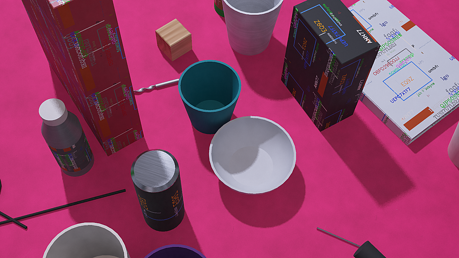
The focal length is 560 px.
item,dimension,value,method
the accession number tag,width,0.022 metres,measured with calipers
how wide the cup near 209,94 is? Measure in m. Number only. 0.081
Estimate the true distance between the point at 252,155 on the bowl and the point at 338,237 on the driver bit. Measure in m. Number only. 0.158
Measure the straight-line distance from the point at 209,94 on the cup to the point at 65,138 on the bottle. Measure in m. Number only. 0.223
